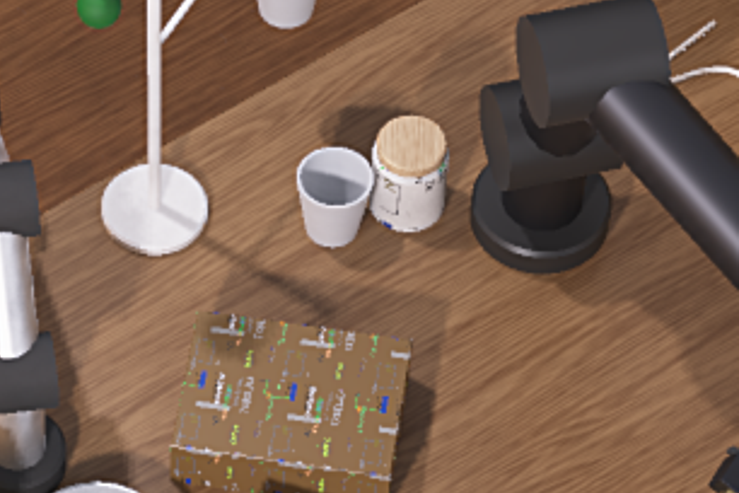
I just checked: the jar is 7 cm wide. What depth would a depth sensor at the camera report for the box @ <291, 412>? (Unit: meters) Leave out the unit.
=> 3.65
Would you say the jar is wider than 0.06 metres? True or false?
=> true
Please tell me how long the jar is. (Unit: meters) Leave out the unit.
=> 0.11
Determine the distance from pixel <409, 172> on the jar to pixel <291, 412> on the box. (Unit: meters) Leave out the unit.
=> 0.27
